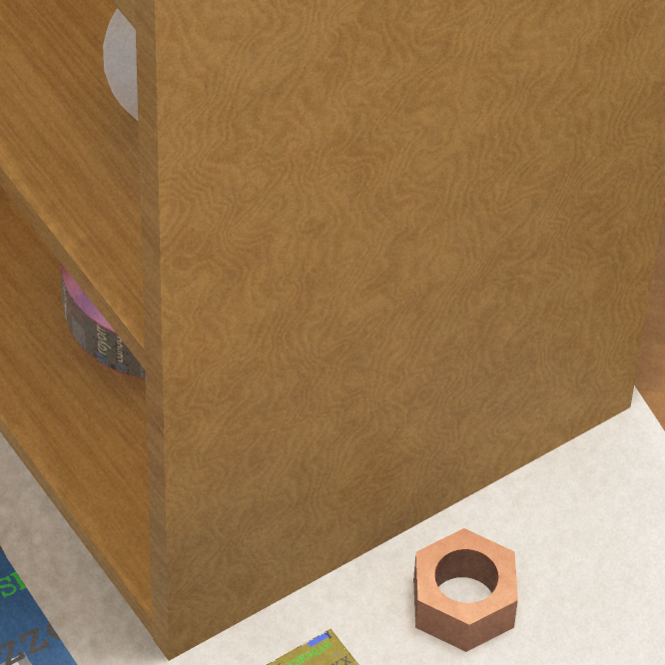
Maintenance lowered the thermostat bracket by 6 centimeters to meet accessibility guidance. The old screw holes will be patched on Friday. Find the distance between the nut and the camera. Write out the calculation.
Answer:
Real span ~ 3.9 cm
Endpoints: (415, 592), (516, 587)
Span in pixels = sqrt((516 - 415)**2 + (592 - 587)**2) = 101 px
Focal length ~ 3440 px
Depth = focal length * real span / span in pixels = 3440 * 3.9 / 101 = 132.8 cm
